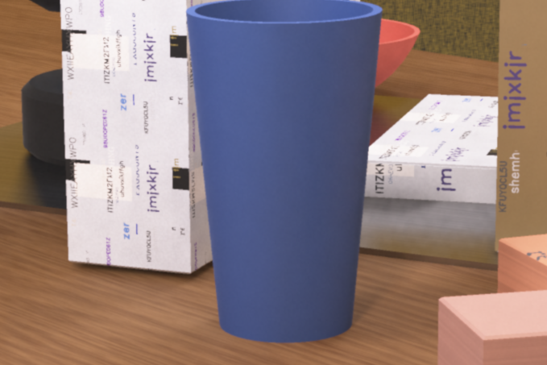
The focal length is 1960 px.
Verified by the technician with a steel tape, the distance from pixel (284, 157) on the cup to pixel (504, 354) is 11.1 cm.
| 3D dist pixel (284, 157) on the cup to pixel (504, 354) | 11.1 cm. |
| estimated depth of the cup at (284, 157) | 52.2 cm. |
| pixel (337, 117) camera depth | 52.3 cm. |
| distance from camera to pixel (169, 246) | 60 cm. |
